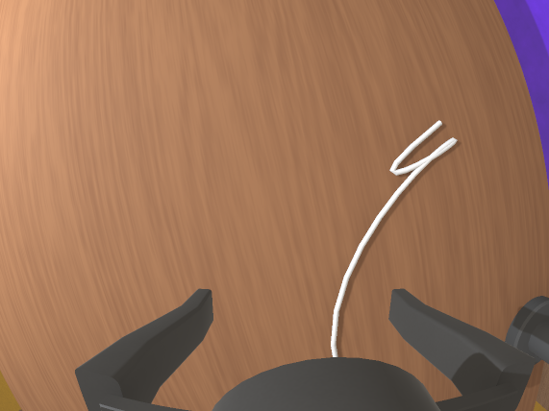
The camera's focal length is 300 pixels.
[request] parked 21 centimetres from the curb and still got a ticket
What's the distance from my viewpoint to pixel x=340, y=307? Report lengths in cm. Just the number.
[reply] 25
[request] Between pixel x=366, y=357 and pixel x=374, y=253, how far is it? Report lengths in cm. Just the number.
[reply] 11
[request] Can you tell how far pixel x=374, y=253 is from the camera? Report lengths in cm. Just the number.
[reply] 25
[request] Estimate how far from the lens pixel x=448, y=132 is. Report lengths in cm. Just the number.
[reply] 24
